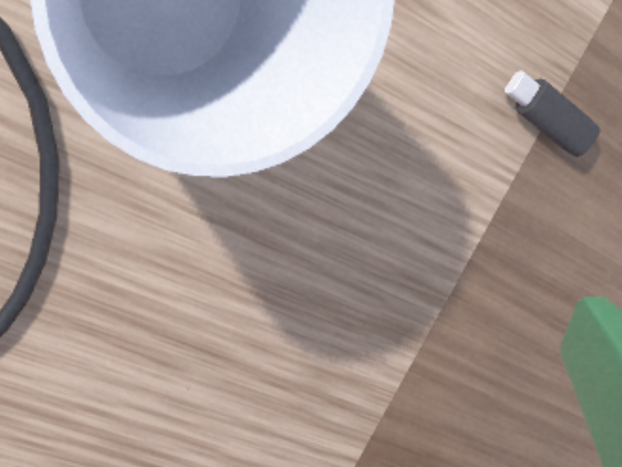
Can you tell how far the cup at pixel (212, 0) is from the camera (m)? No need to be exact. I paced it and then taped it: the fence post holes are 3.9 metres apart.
0.25 metres
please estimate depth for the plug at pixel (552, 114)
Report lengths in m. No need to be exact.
0.3 metres
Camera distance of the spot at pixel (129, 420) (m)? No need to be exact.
0.29 metres
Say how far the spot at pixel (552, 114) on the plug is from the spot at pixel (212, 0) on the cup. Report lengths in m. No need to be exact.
0.15 metres
